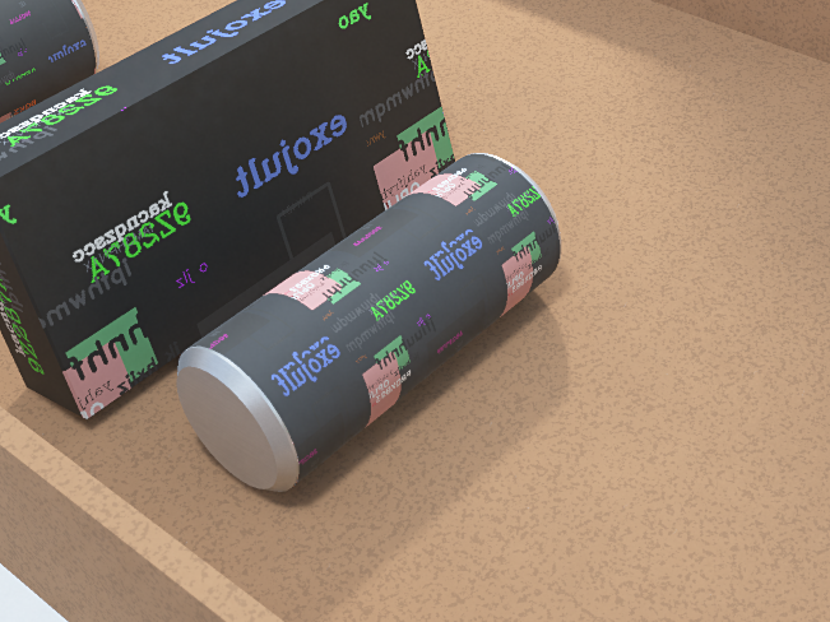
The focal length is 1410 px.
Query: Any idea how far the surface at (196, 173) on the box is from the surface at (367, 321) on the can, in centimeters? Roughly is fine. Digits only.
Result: 9
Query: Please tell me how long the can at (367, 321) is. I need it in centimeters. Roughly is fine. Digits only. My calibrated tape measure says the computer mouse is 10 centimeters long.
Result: 14
